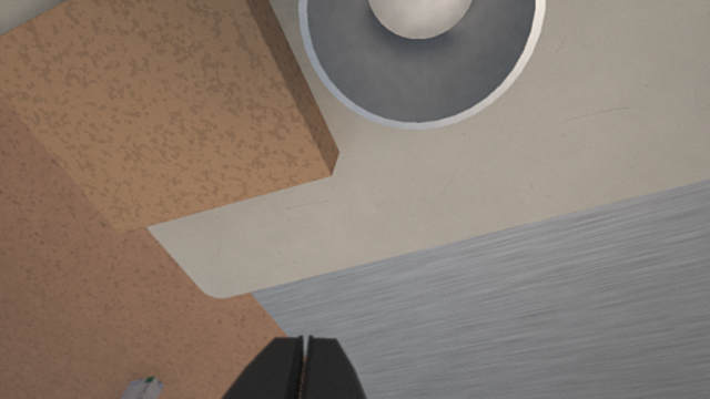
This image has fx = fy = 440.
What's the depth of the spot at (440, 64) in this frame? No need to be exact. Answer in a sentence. The spot at (440, 64) sits about 8 inches away.
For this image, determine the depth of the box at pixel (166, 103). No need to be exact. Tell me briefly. Close to 9 inches.
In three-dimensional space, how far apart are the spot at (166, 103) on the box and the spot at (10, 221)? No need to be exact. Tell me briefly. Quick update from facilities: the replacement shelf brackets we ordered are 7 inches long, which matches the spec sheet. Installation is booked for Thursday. About 60 inches.
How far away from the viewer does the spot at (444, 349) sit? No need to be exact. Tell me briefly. Looks like 15 inches.
